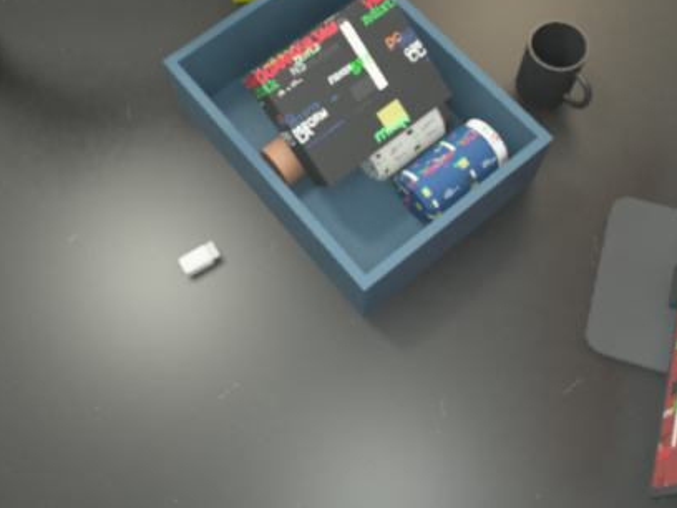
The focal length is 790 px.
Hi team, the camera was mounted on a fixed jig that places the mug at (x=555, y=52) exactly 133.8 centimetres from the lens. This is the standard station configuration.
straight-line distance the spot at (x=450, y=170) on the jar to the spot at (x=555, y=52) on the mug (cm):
32.4
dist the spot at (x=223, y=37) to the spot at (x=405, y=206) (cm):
39.8
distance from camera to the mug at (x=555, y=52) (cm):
133.8
